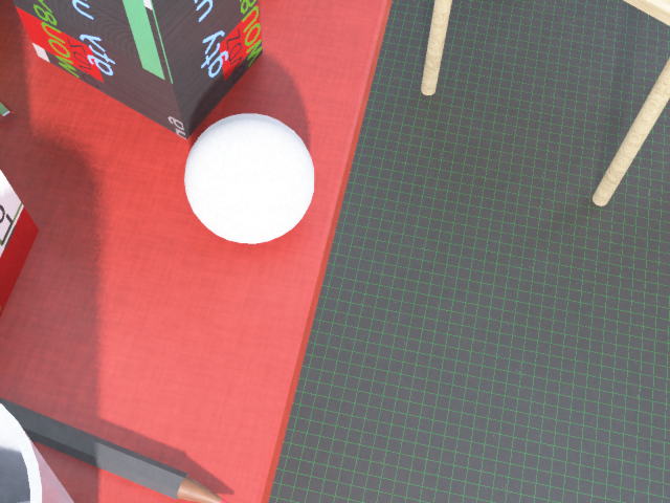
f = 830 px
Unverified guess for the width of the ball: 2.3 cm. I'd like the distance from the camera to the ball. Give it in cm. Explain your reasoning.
Actual size ≈ 5.4 cm
Opposite edges: (184, 178), (313, 178)
Apparent size = 313 − 184 = 129 px
Distance from the camera = focal length × actual size / apparent size = 830 × 5.4 / 129 = 34.7 cm
